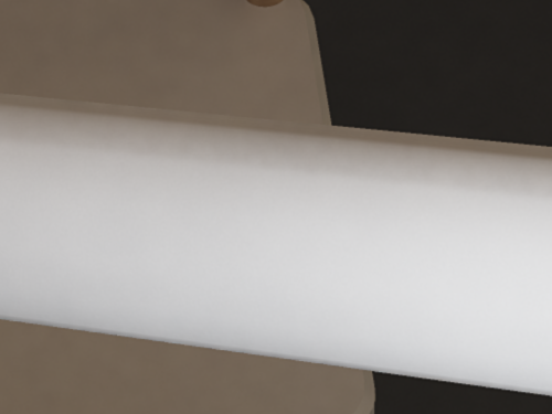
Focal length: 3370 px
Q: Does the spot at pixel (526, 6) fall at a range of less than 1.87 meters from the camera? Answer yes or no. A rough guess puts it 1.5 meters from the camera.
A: no
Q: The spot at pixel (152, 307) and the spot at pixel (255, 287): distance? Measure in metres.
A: approx. 0.031 meters
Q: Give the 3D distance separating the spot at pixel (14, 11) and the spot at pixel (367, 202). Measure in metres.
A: approx. 1.473 meters
